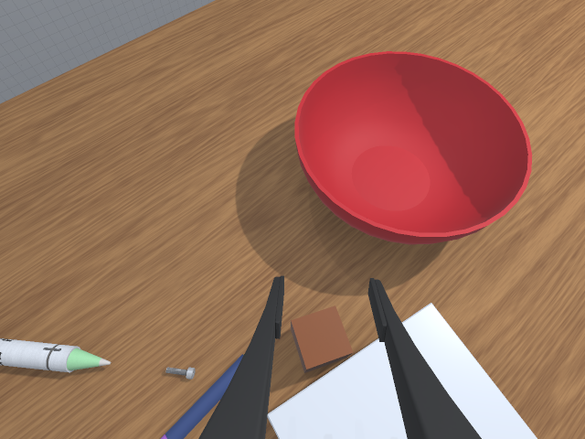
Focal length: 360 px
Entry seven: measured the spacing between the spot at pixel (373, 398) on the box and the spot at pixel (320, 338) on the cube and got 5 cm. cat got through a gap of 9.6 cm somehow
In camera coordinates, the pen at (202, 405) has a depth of 25 cm.
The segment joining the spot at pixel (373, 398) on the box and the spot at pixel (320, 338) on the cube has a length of 5 cm.
